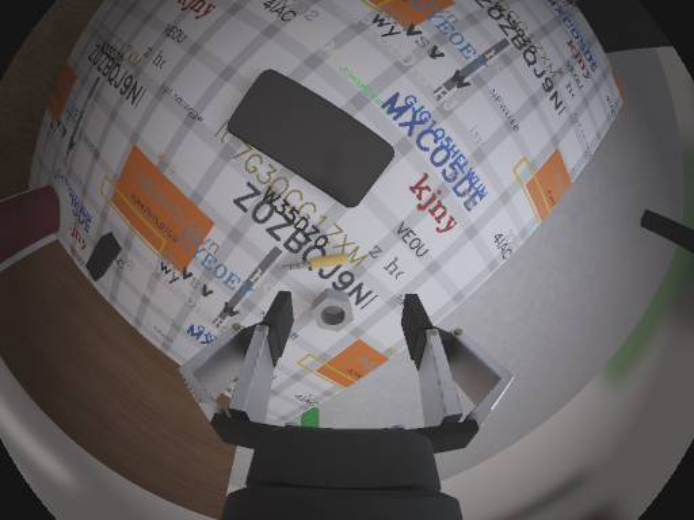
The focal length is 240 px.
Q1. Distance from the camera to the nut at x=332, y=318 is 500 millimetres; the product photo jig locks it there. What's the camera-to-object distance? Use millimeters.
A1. 500 millimetres

